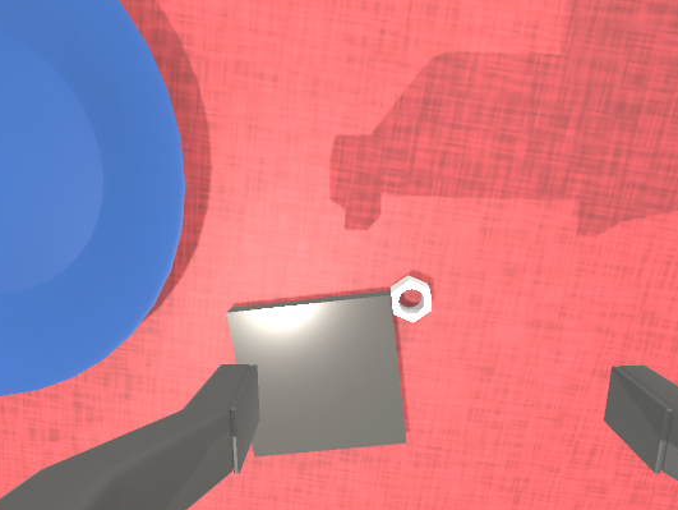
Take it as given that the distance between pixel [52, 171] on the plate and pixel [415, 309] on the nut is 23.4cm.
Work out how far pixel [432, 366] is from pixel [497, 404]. 5.2cm
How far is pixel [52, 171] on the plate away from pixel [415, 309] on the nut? 23.4cm
